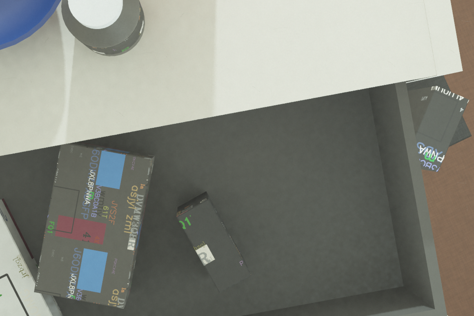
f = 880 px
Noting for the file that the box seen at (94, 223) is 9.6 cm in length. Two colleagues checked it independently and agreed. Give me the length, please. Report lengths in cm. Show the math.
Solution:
Real size ≈ 9.6 cm (from the question)
No estimate is needed, so the answer is 9.6 cm.
